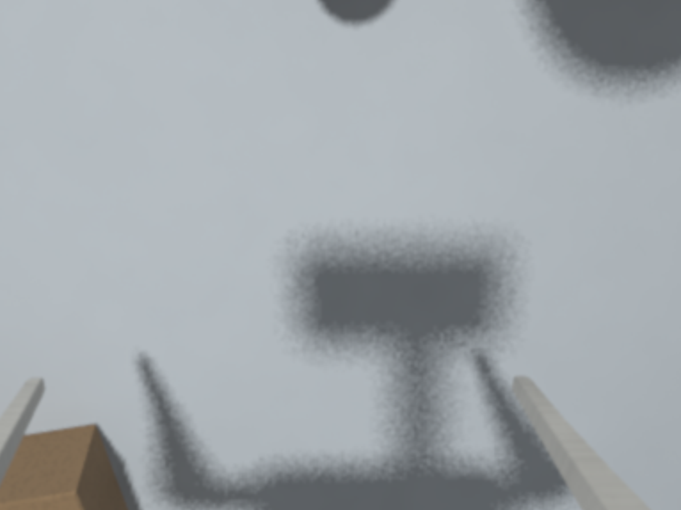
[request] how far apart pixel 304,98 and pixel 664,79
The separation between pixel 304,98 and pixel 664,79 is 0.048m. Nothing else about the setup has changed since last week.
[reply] 0.048m
